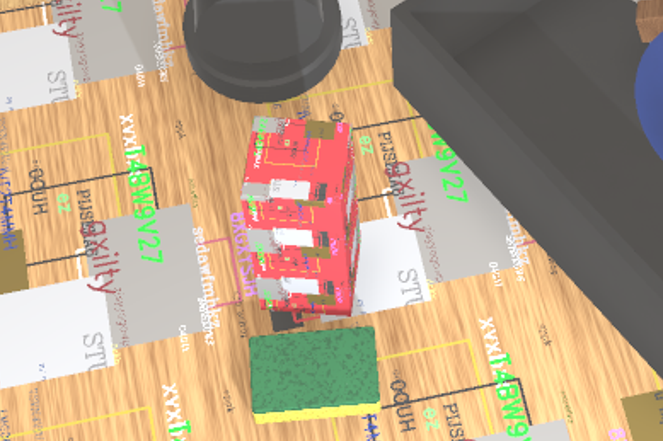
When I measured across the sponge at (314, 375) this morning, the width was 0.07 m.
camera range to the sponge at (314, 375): 1.55 m
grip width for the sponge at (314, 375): 0.07 m
